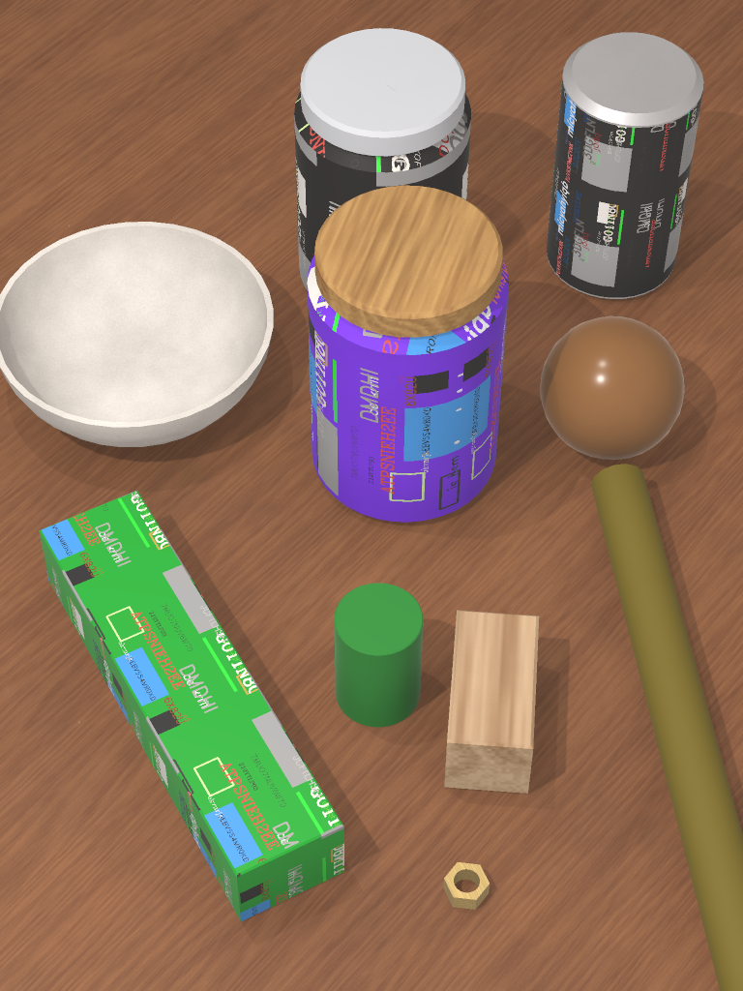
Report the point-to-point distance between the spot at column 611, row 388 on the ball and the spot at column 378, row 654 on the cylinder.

Approx. 177 millimeters.

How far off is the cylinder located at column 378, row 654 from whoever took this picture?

Approx. 875 millimeters.

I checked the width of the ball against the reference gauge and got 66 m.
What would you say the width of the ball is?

66 m can't be right. It looks like about 66 millimeters.

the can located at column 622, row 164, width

Approx. 64 millimeters.

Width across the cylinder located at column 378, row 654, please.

Approx. 36 millimeters.

